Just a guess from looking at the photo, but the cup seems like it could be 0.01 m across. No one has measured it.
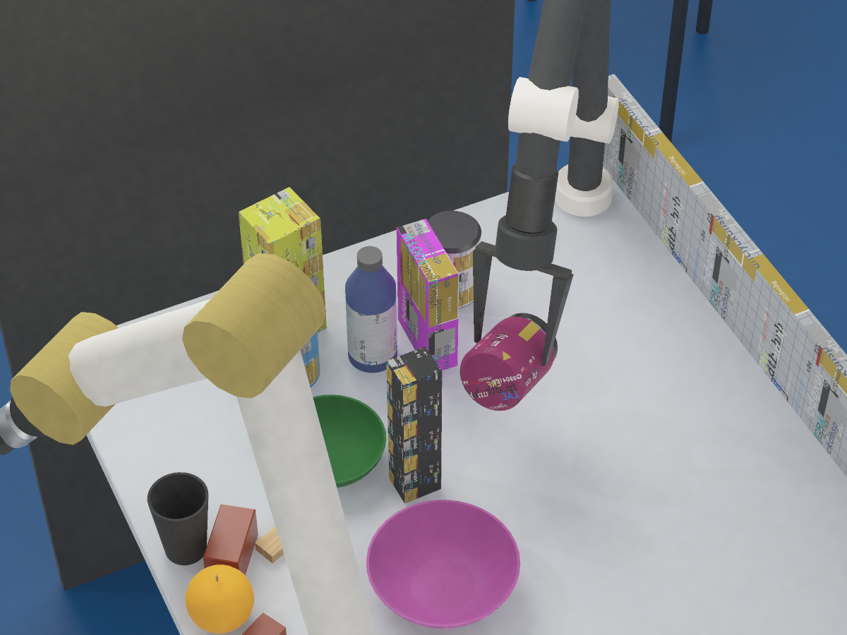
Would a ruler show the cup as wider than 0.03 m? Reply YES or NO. YES
